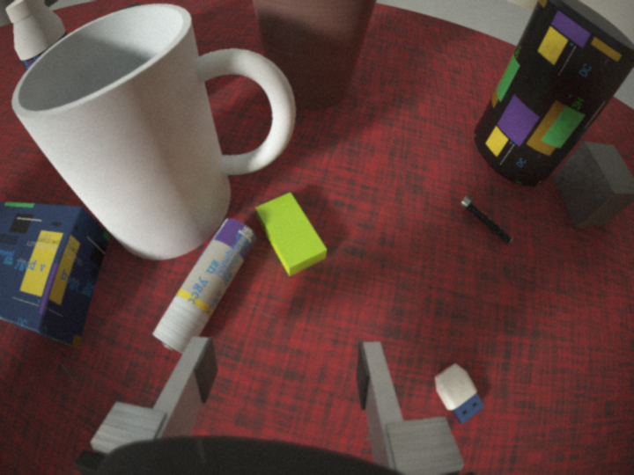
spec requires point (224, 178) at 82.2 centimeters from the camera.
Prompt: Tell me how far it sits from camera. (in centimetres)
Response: 16.1

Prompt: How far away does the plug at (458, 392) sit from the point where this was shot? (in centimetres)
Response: 12.7

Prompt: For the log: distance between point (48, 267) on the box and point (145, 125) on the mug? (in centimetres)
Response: 8.8

